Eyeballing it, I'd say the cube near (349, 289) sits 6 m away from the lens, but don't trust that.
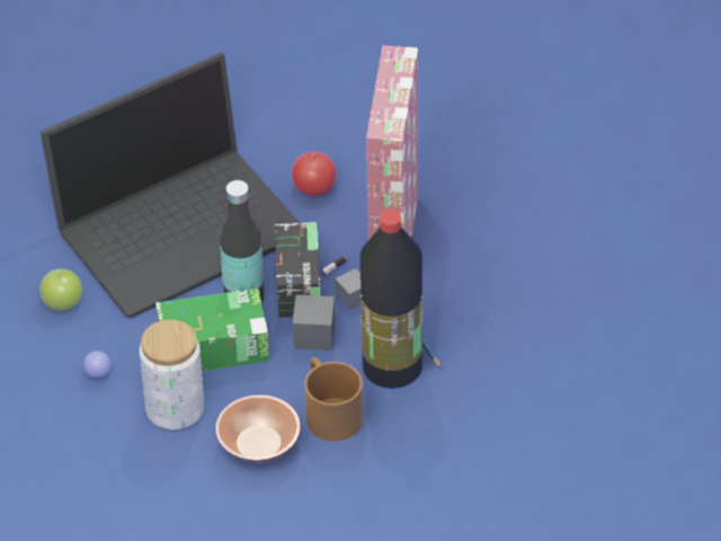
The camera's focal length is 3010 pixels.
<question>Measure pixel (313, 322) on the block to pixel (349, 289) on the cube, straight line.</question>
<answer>Approximately 0.1 m.</answer>
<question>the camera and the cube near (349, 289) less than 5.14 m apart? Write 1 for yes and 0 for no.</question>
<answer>1</answer>
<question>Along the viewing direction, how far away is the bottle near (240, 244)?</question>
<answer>Approximately 4.36 m.</answer>
